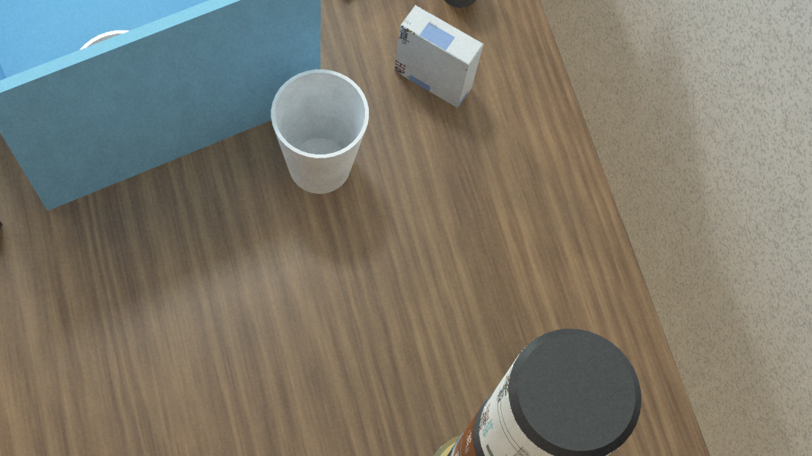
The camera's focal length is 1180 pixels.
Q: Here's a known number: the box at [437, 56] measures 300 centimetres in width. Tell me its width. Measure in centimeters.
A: It looks closer to 7.5 centimetres, so I'd double-check that 300 centimetres.
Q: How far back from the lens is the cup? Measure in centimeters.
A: ~103.6 centimetres
